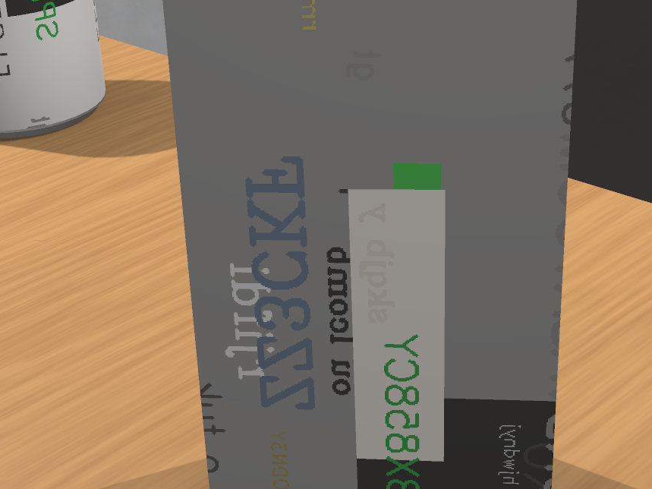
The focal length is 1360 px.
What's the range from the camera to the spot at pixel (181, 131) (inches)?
~9.7 in.
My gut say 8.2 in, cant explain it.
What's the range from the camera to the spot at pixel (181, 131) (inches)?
~9.7 in.
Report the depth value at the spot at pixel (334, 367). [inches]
~10.5 in.
